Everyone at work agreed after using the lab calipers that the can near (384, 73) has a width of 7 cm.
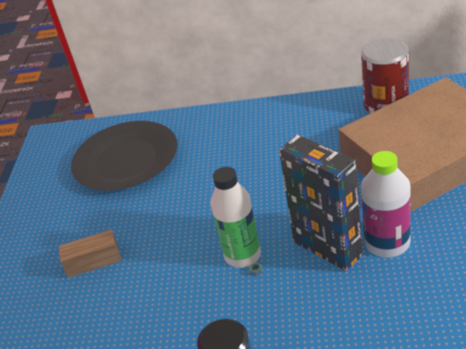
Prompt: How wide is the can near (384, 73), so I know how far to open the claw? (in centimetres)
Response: 7 centimetres

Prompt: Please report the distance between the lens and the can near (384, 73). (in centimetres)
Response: around 106.2 centimetres

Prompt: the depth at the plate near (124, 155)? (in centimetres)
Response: around 115.3 centimetres

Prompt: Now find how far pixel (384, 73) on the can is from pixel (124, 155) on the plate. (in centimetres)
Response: around 44.1 centimetres

